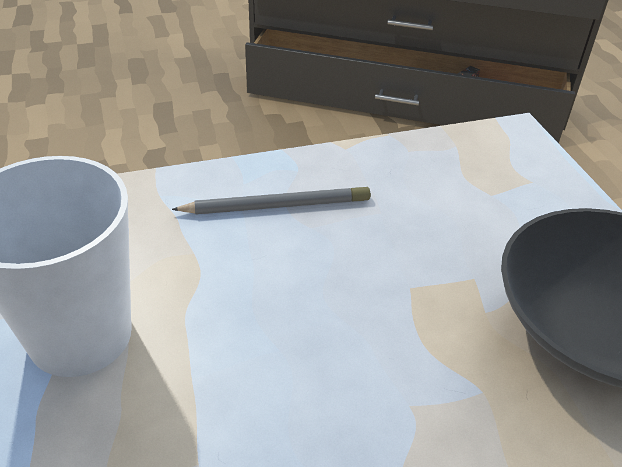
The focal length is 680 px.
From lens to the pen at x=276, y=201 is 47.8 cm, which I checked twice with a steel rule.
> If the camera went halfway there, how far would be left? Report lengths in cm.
23.9 cm.
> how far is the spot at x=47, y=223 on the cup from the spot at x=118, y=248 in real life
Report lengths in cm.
7.1 cm.
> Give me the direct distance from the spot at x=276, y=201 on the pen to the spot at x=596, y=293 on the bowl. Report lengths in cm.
21.7 cm.
